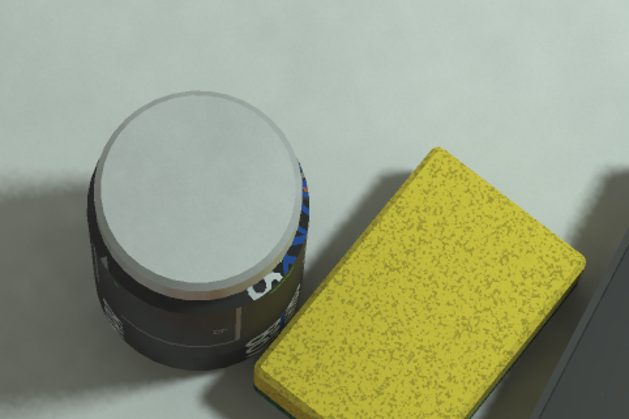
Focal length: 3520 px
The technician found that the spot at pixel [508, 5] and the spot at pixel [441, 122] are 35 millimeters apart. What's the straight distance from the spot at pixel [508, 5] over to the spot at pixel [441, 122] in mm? 35 millimeters
